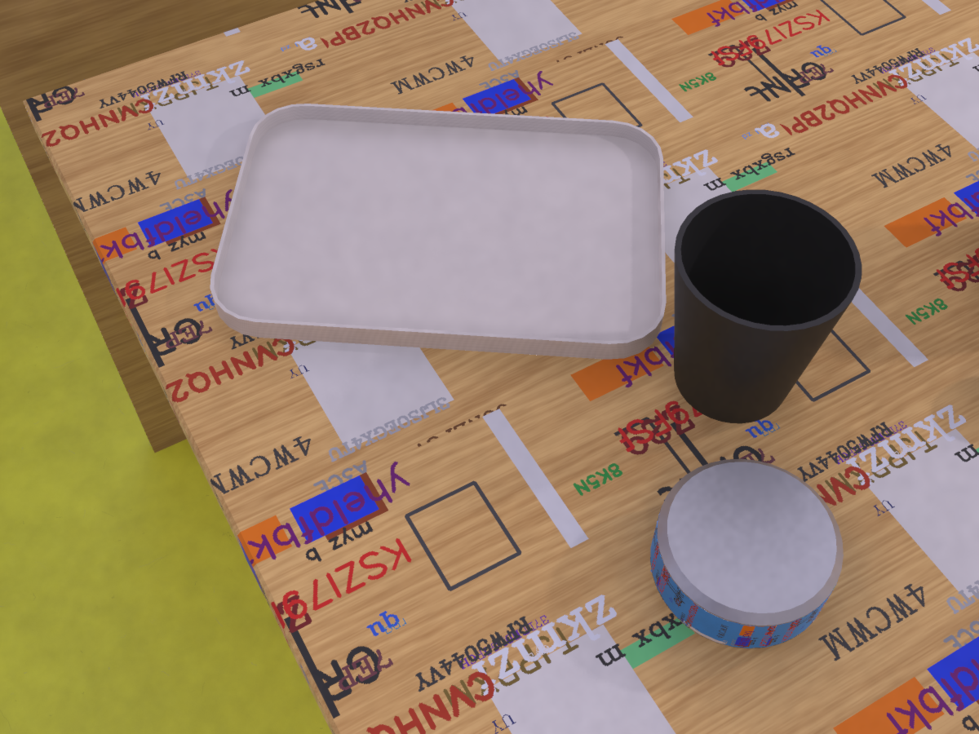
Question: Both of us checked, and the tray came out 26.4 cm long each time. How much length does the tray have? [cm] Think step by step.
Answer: Actual size = 26.4 cm (your figure)
Answer: 26.4 cm
